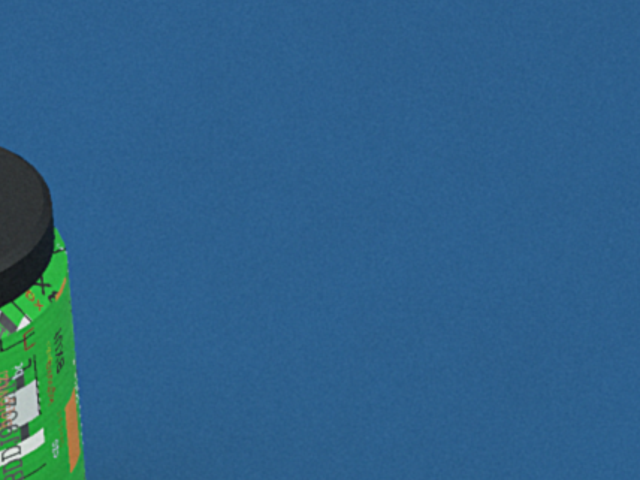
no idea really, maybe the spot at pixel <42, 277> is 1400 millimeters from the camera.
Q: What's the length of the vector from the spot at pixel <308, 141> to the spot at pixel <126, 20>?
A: 84 millimeters
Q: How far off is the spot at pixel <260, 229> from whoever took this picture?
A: 1249 millimeters
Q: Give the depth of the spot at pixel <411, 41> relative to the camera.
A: 1317 millimeters
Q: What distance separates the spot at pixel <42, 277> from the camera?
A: 1067 millimeters
